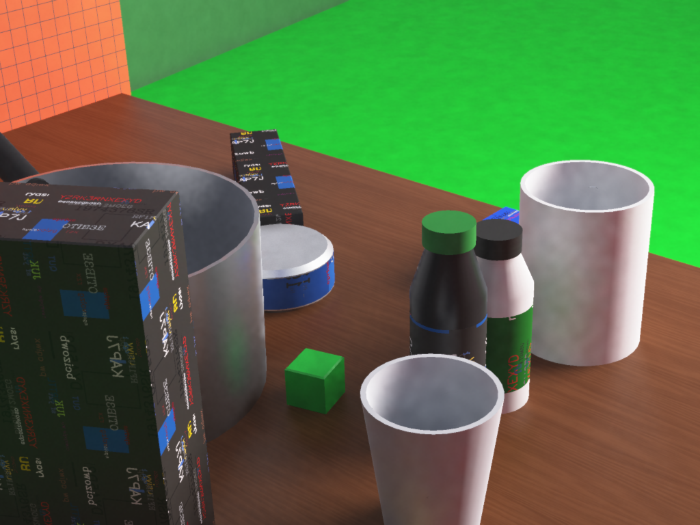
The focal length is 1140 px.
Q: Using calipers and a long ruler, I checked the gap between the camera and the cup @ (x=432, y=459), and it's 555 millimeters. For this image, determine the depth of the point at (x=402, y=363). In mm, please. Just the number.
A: 605
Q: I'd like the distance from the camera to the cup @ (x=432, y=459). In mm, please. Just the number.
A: 555
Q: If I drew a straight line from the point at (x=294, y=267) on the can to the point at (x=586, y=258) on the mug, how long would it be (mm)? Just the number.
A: 212
